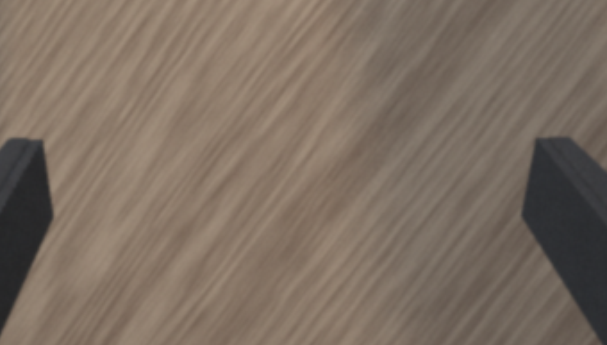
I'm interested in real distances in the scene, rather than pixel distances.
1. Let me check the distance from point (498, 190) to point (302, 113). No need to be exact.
approximately 6 cm
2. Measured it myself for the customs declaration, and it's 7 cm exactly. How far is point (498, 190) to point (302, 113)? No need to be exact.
7 cm
